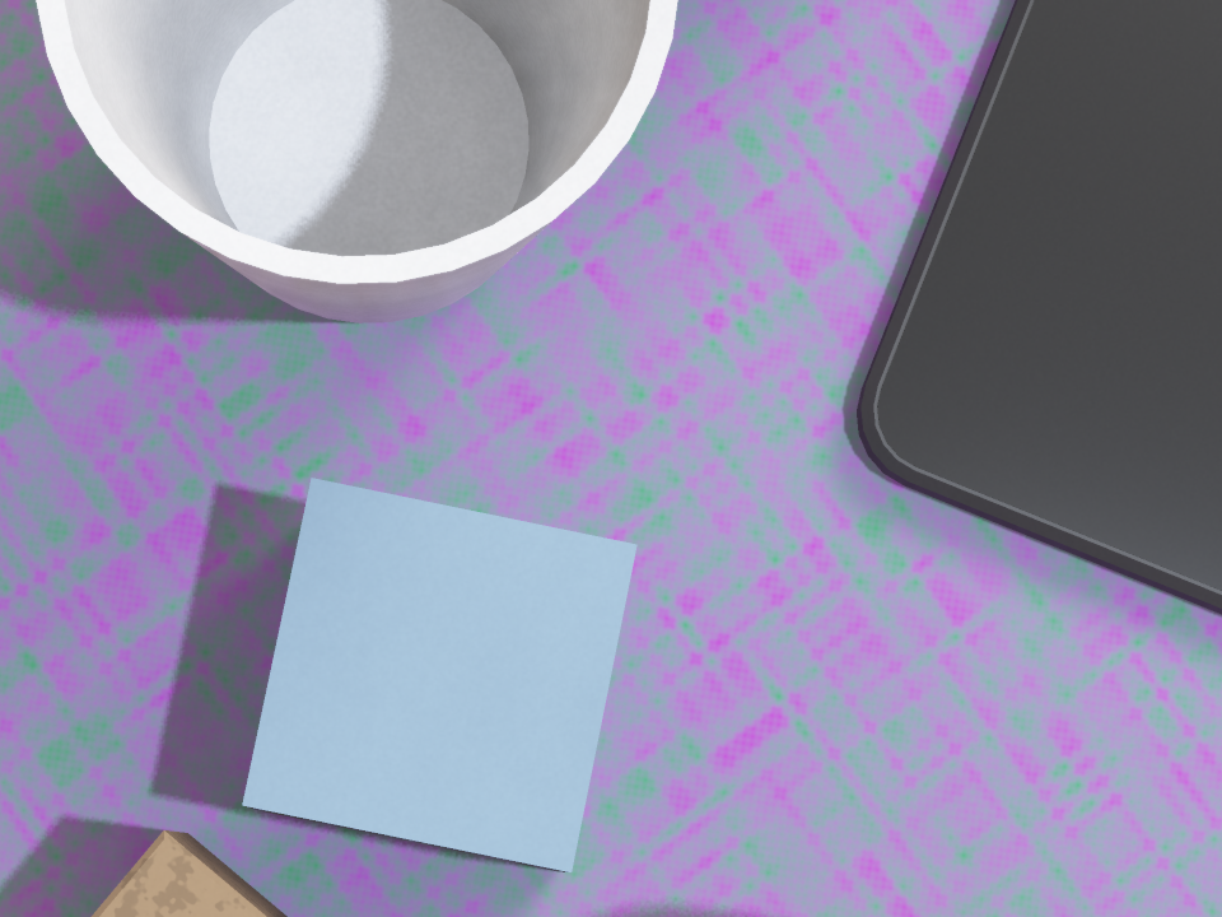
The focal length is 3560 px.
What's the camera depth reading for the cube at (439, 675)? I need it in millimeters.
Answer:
About 440mm from the camera.
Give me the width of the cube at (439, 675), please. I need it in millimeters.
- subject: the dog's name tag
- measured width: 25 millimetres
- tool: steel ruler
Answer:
Somewhere near 41mm.
